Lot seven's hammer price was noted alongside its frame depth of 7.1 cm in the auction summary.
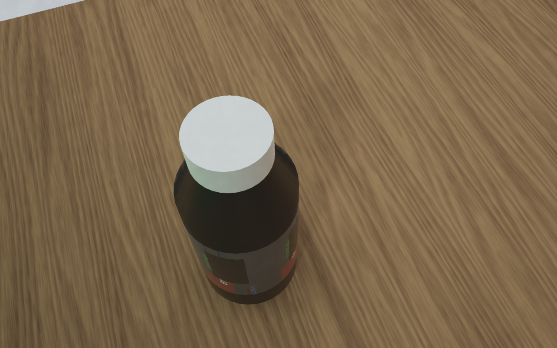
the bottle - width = 4.5 cm
